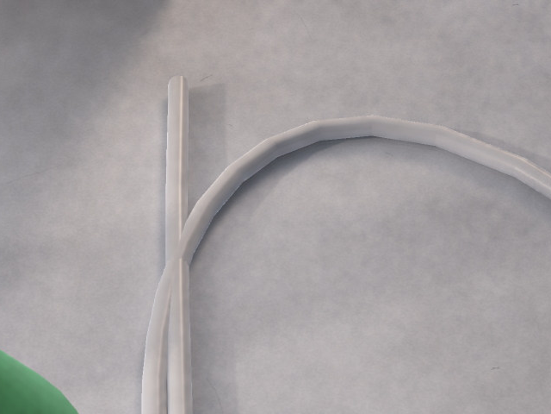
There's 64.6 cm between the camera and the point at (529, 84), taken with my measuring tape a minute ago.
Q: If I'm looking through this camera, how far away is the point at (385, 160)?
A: 61 cm.
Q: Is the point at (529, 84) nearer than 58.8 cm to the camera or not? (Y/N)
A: N
